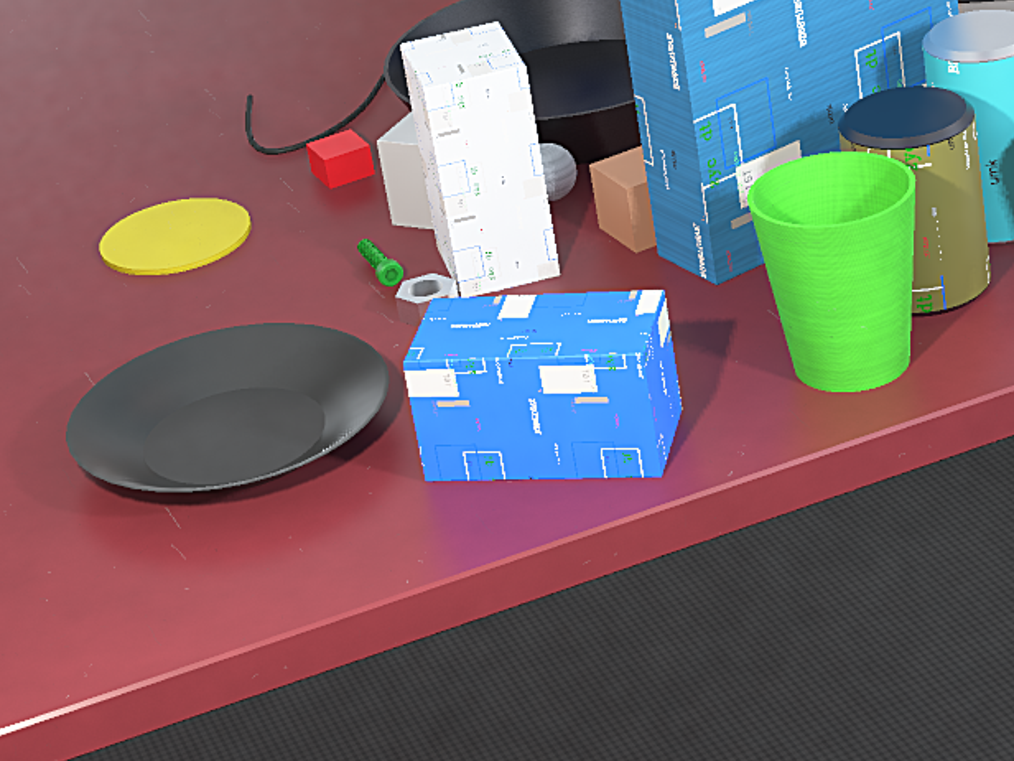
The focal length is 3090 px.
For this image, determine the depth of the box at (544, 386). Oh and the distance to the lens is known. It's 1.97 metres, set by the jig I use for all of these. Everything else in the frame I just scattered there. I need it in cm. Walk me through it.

Depth ≈ 197.0 cm, as given
There's nothing to calculate: the depth is 197.0 cm.
